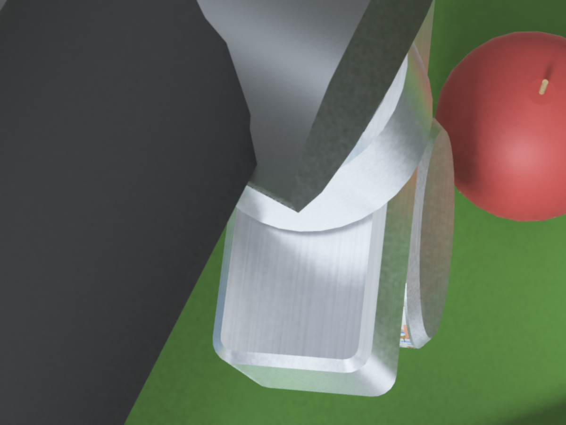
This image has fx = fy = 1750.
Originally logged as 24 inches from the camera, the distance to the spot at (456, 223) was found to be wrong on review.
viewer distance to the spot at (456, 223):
32 inches.
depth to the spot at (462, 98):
30 inches.
